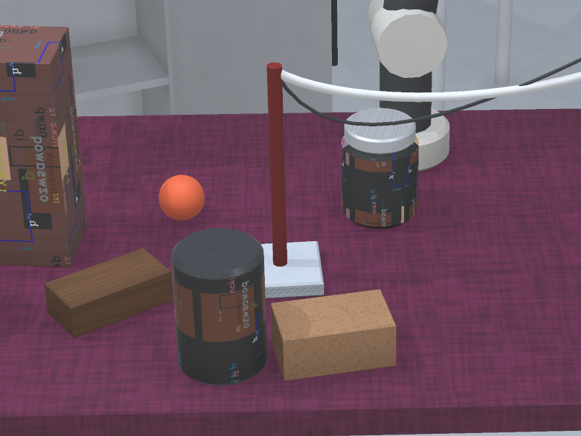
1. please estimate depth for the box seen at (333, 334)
The range from the camera to the box seen at (333, 334) is 4.7 ft.
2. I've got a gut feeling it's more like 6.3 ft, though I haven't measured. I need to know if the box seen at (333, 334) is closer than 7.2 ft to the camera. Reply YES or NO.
YES
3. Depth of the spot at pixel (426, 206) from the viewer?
In camera coordinates, the spot at pixel (426, 206) has a depth of 5.5 ft.
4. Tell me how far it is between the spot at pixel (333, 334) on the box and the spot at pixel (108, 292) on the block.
The direct distance between the spot at pixel (333, 334) on the box and the spot at pixel (108, 292) on the block works out to 0.7 ft.
